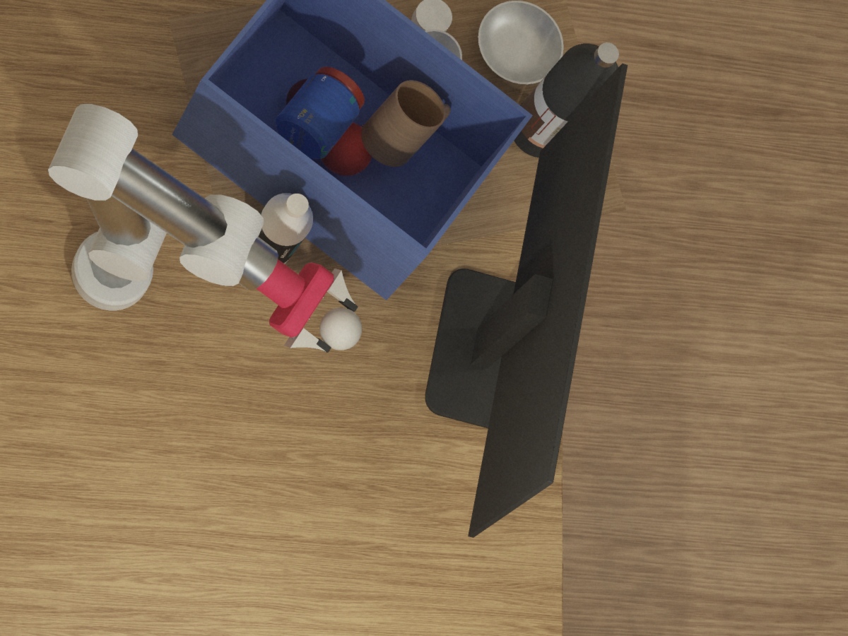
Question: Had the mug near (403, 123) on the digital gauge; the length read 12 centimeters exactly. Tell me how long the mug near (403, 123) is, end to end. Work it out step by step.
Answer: Physical size ≈ 12.0 cm (as stated)
Answer: 12.0 cm
